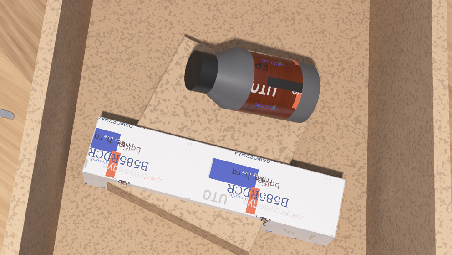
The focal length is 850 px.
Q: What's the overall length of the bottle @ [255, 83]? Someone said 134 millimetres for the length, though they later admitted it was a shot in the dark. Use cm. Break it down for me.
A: Distance ≈ 63.4 cm
Edge pixels: (185, 68), (318, 96)
Size in the image = √((318 − 185)² + (96 − 68)²) = 136 px
Actual size = distance × size in the image ÷ focal length = 63.4 × 136 ÷ 850 = 10.1 cm
